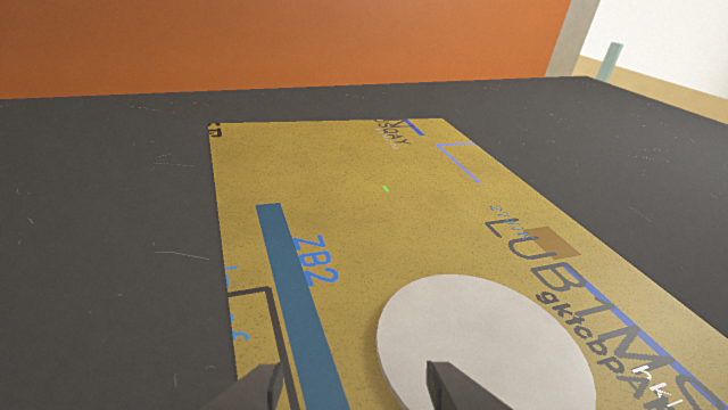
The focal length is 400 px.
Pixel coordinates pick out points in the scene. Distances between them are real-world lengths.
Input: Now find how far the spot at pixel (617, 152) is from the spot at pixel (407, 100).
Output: Straight line: 0.253 meters.
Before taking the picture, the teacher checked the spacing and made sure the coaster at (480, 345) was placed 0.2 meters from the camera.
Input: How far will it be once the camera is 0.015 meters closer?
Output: That comes to 0.185 meters.
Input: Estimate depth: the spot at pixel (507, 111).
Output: It's 0.542 meters away.
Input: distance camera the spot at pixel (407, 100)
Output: 0.527 meters.
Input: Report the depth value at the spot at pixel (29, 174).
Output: It's 0.285 meters away.
